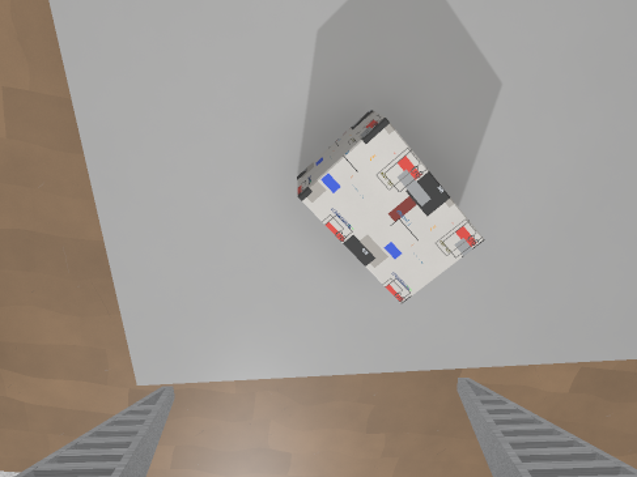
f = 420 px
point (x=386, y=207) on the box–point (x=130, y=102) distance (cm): 16.6
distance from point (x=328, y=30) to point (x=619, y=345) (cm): 33.4
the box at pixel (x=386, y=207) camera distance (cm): 23.6
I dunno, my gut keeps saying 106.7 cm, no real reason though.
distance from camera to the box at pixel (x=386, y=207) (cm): 23.6
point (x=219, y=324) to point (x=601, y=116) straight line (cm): 29.9
